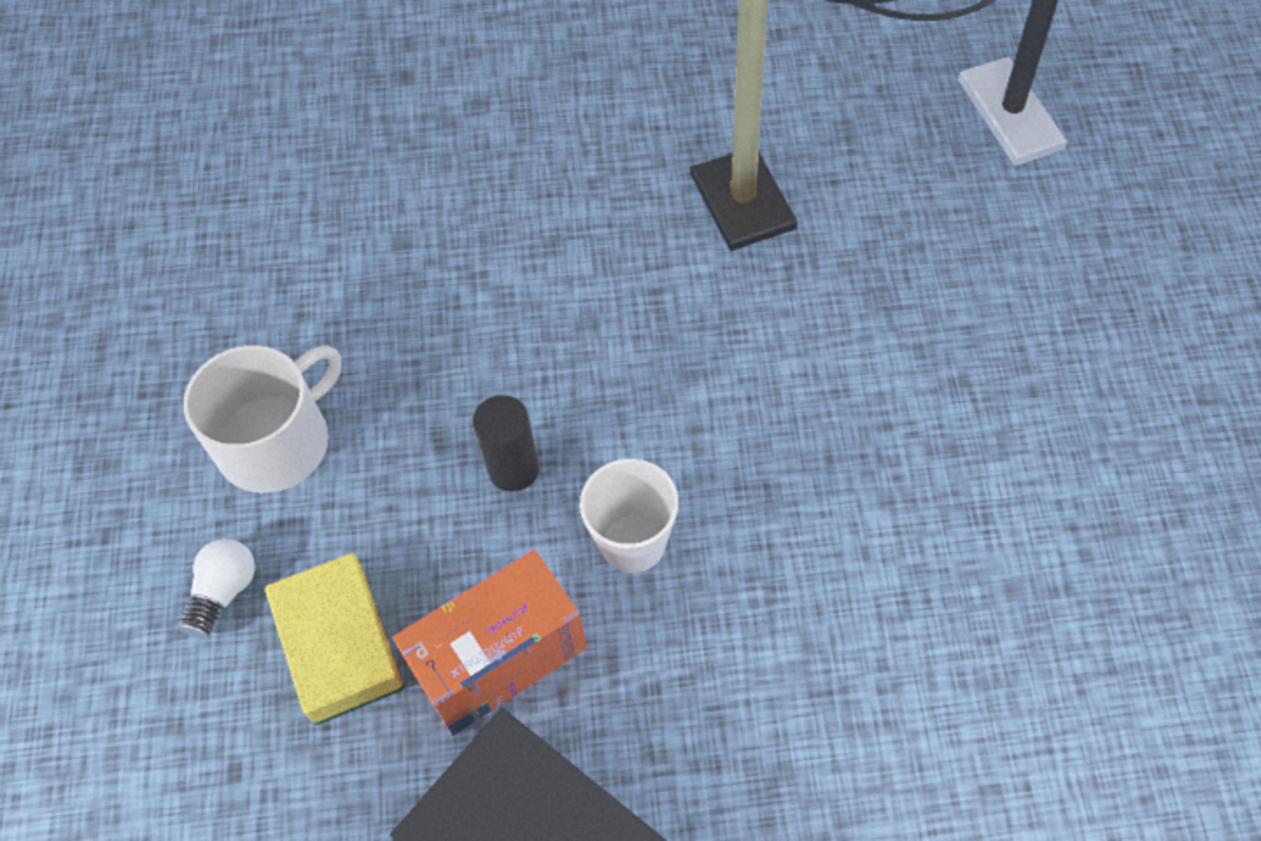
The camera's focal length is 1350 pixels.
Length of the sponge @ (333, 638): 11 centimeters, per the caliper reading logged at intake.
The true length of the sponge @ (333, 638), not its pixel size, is 11 centimeters.
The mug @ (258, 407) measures 10 centimeters across.
